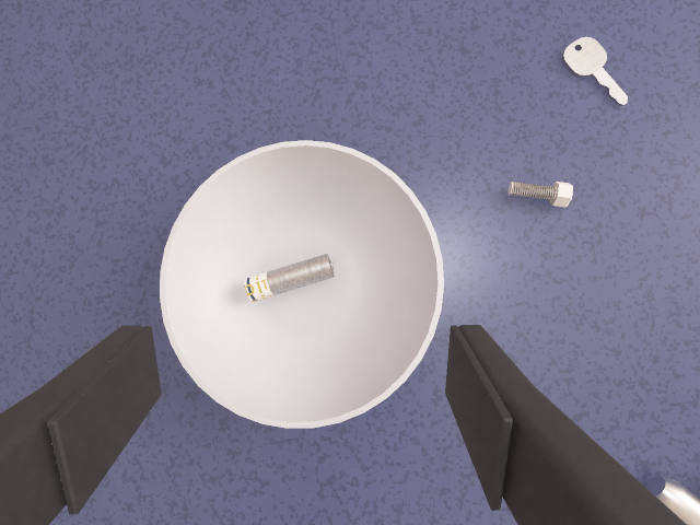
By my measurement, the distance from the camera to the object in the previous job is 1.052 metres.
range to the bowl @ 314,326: 0.246 metres
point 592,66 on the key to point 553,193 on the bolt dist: 0.084 metres
